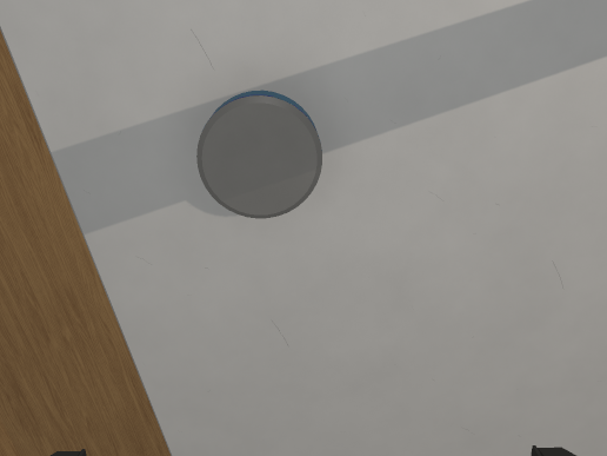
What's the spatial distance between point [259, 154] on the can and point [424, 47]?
About 13.6 cm apart.
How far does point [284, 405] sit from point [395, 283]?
Estimated: 15.1 cm.
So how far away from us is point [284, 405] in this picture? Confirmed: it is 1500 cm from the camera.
It looks closer to 47.2 cm, so I'd double-check that 1500 cm.
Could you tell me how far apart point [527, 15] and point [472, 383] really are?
Estimated: 30.1 cm.
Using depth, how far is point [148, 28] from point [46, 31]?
Straight line: 6.8 cm.
